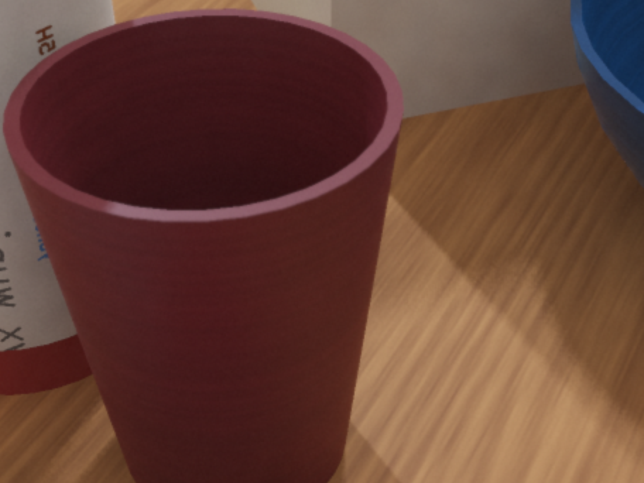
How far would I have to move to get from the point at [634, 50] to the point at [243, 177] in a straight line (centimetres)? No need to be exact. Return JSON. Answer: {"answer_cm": 15}
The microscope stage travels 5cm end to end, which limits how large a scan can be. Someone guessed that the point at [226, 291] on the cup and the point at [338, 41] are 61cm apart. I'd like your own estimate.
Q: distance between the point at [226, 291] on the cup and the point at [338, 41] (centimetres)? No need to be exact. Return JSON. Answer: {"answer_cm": 6}
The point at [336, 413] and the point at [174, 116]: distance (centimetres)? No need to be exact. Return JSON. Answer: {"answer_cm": 7}
